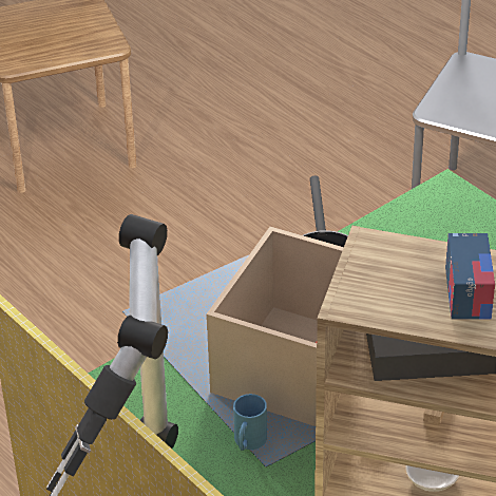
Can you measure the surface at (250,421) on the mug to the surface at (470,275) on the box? Somewhere around 0.74 m.
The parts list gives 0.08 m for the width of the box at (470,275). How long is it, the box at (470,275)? It's 0.15 m long.
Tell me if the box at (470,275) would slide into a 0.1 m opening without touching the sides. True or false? True.
